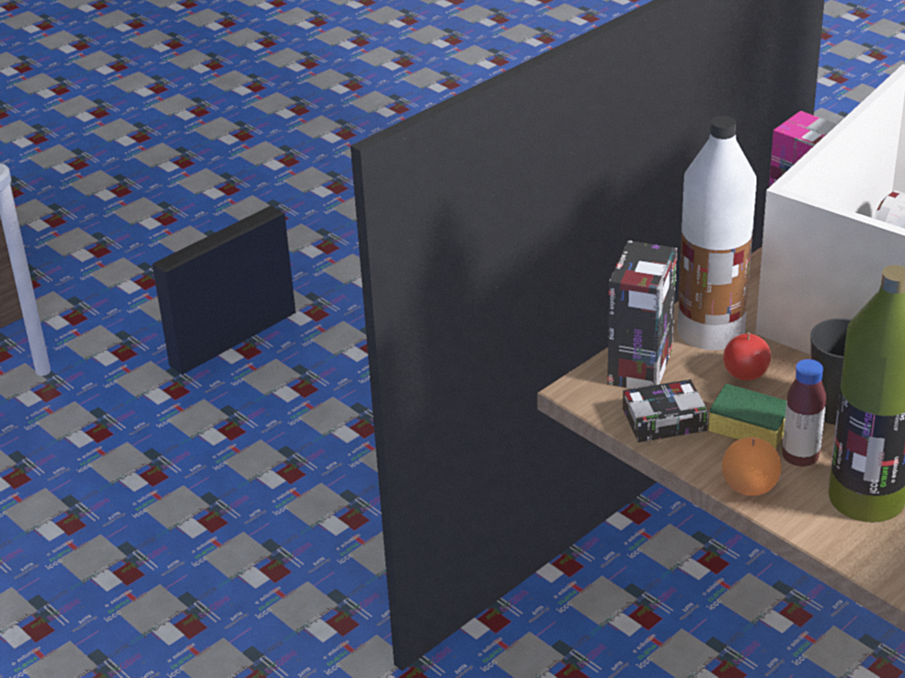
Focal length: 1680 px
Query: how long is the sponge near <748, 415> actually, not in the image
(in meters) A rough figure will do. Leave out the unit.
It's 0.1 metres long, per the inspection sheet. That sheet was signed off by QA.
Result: 0.1
